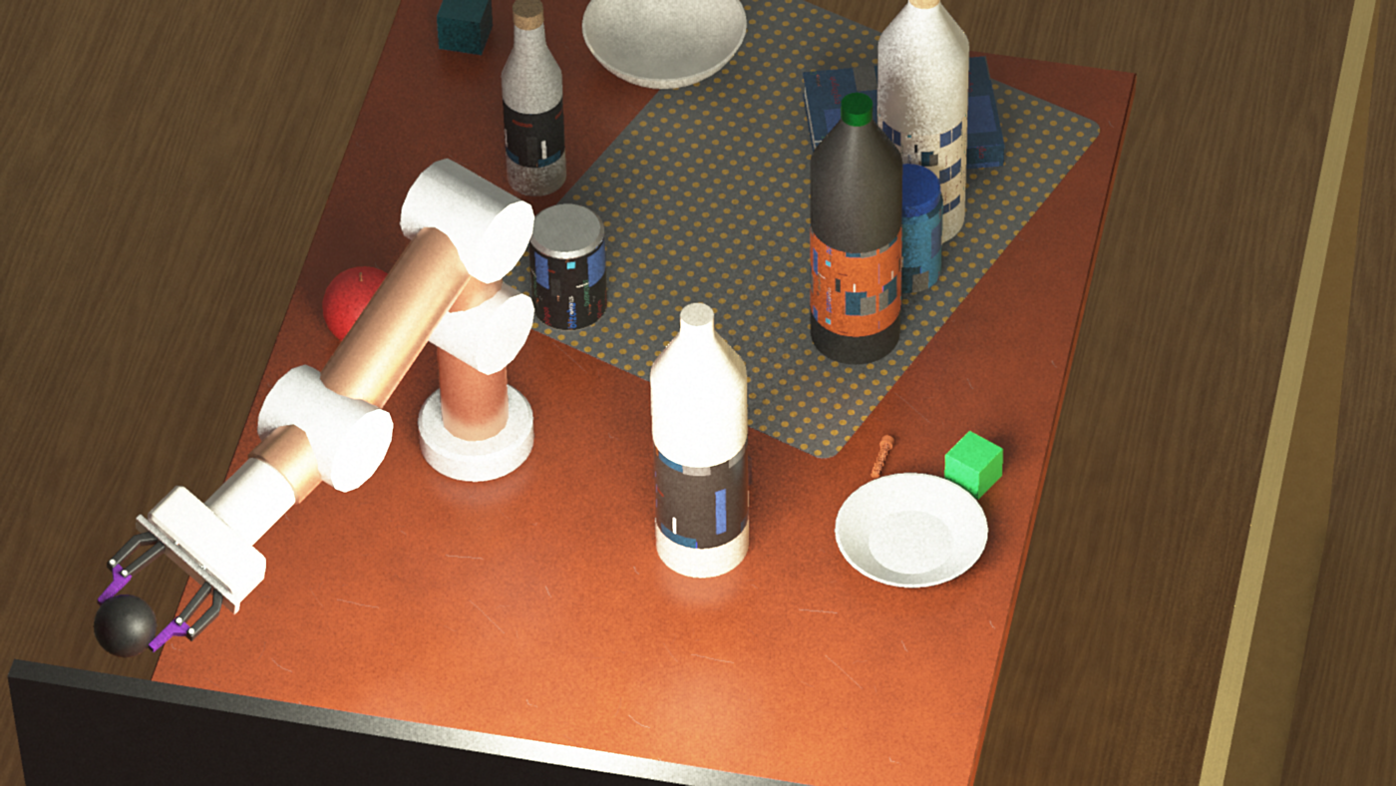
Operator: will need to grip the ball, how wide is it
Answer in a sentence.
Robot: That'd be about 0.06 metres.
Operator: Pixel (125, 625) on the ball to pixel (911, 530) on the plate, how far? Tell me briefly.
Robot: Straight line: 0.78 metres.
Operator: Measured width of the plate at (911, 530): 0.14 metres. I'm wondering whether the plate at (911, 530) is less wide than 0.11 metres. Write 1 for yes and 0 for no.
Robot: 0
